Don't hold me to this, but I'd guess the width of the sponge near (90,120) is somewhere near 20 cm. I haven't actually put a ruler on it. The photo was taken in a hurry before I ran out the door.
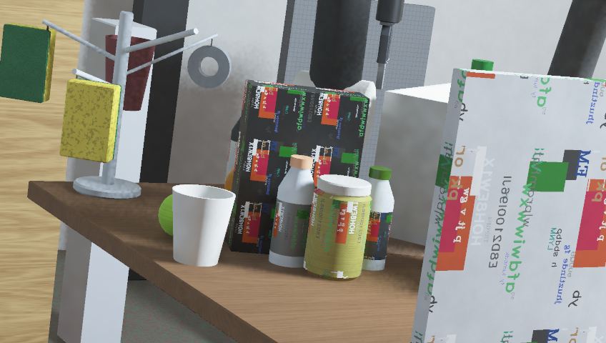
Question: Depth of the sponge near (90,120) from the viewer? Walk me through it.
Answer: True span ≈ 7.8 cm
Opposite edges: (63, 117), (117, 123)
Span in the image = √((117 - 63)² + (123 - 117)²) = 54 px
Focal length ≈ 1370 px
Depth = focal length · true span / span in the image = 1370 · 7.8 / 54 = 197.9 cm
